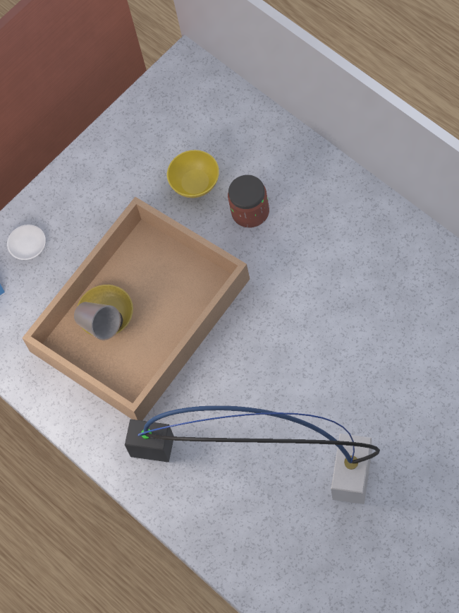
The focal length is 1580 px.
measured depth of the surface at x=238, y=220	345 cm.
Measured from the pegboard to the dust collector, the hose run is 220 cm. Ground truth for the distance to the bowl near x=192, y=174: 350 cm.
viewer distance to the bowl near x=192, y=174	350 cm.
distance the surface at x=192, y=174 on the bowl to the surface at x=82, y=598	108 cm.
